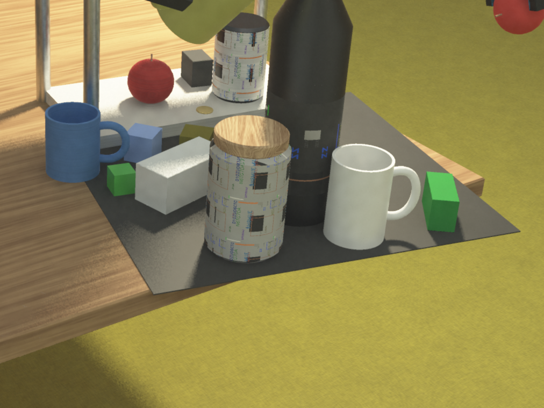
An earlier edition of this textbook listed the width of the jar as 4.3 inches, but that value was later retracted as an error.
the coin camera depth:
59.4 inches
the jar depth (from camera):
45.3 inches
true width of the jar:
3.3 inches
